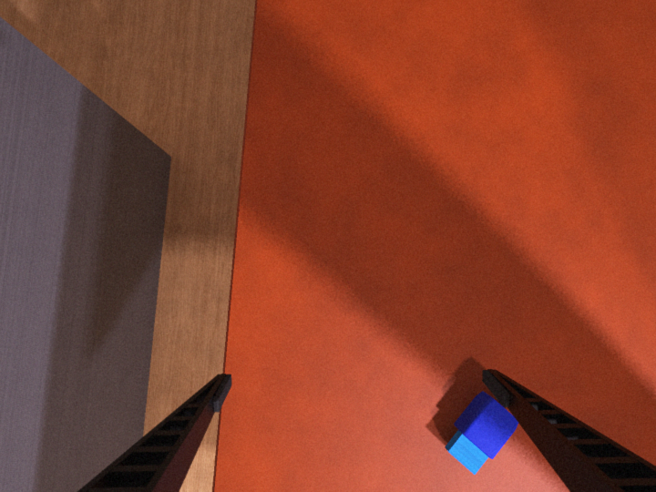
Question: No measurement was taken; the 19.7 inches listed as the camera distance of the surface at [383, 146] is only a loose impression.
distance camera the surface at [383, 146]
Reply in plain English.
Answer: The distance from the camera to the surface at [383, 146] is 10.9 inches.

